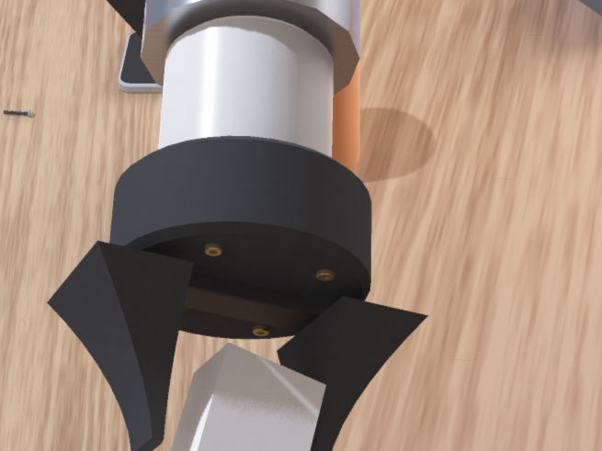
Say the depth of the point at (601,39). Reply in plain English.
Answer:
120.7 centimetres.
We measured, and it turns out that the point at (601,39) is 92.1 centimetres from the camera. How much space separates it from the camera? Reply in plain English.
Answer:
The camera is 92.1 centimetres from the point at (601,39).
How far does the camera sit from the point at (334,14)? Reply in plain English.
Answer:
Depth: 36.5 centimetres.
